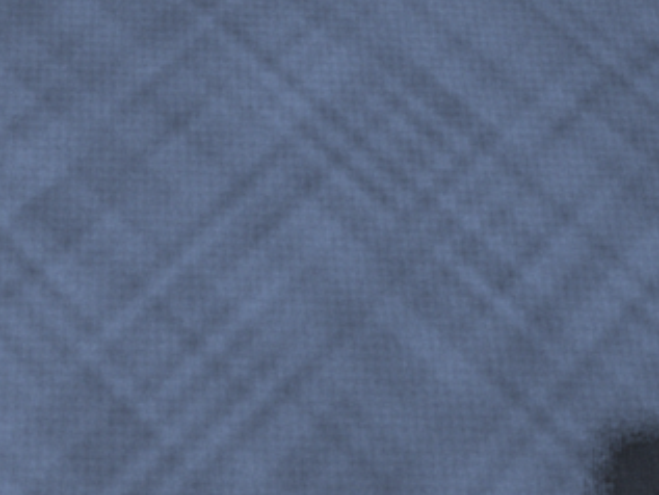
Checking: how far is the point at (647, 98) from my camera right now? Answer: Maybe 225 millimeters.
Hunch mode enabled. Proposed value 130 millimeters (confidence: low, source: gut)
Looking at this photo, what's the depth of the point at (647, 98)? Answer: The camera is 225 millimeters from the point at (647, 98).
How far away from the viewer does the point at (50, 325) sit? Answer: It's about 184 millimeters away.
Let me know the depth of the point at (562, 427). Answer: Approximately 199 millimeters.
